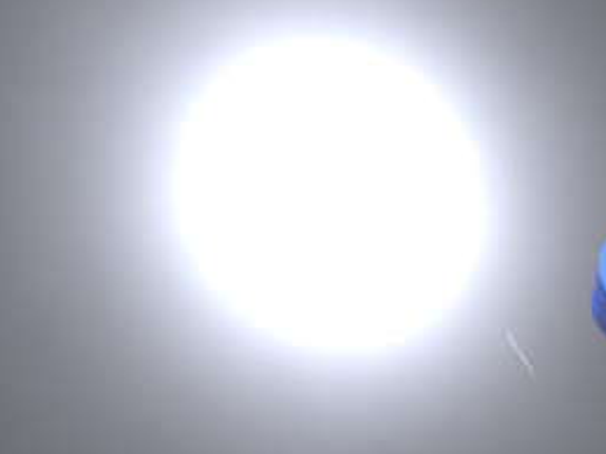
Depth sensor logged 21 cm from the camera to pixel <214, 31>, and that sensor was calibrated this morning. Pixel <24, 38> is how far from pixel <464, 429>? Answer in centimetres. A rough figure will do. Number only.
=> 14
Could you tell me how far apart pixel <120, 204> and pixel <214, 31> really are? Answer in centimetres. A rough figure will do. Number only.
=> 5
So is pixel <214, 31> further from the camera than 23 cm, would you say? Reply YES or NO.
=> NO
